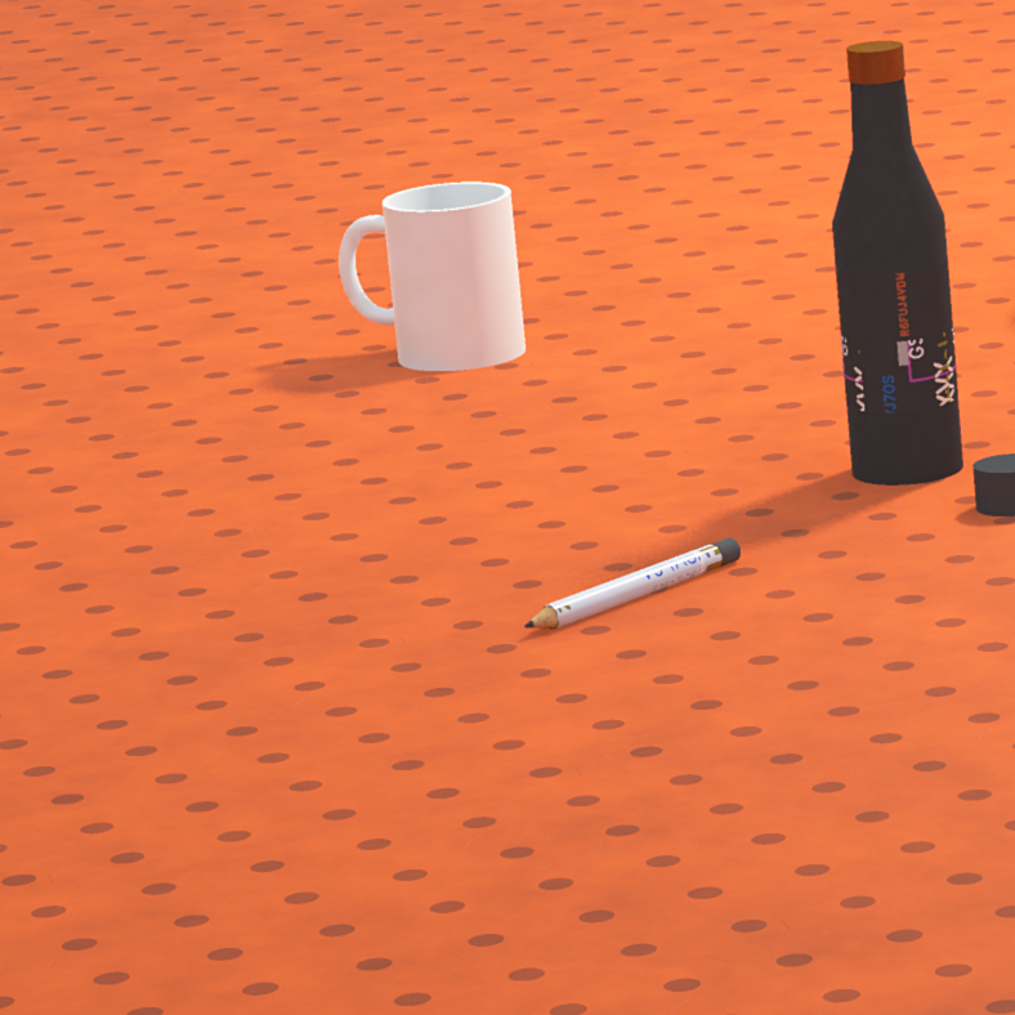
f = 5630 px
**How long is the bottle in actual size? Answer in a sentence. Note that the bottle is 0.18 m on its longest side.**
The span of the bottle along its longest direction is 0.18 m.

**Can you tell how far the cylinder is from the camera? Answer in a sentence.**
The depth of the cylinder is 2.22 m.

